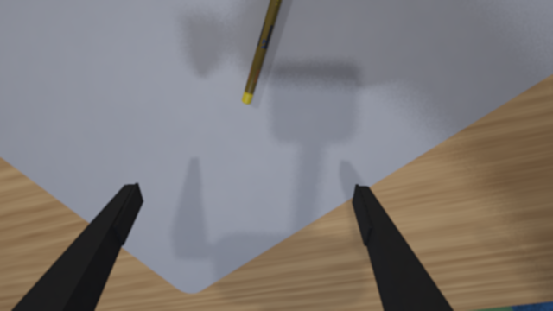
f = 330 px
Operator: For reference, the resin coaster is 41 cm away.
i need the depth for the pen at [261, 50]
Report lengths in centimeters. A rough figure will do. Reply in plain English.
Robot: Its depth is about 23 cm.
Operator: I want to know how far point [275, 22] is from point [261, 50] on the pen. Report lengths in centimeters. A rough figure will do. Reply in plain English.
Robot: 2 cm
